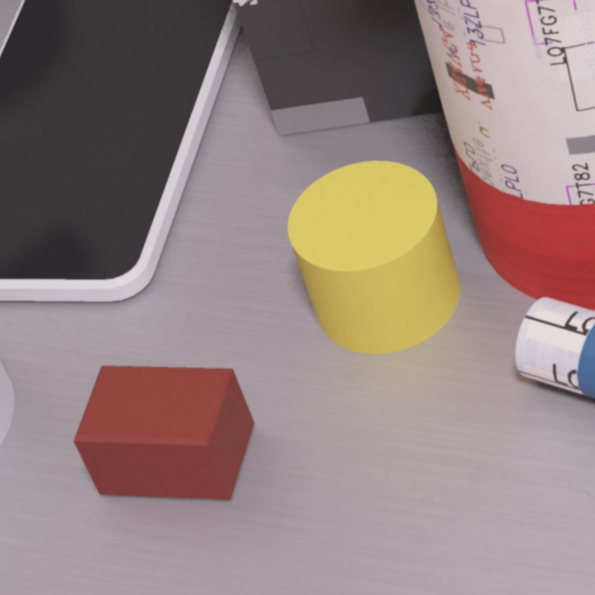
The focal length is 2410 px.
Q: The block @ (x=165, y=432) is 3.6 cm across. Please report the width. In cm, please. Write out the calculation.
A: True size = 3.6 cm (your figure)
There's nothing to calculate: the width is 3.6 cm.
